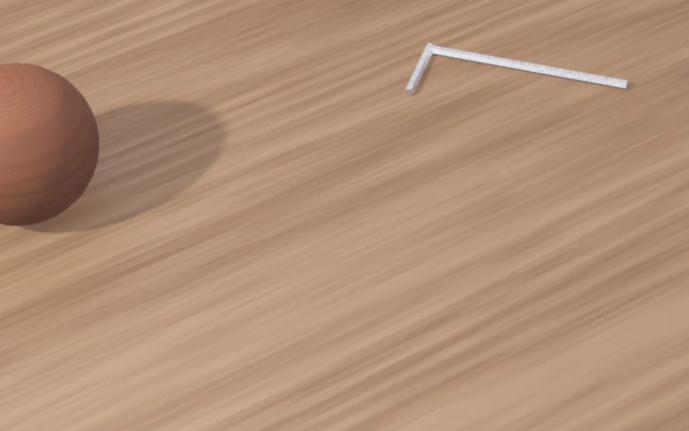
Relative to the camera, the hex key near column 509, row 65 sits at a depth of 23.9 in.
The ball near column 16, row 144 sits 20.4 in from the camera.
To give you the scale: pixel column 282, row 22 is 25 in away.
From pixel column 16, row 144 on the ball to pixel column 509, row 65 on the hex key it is 7.8 in.
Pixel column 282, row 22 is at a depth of 25 in.
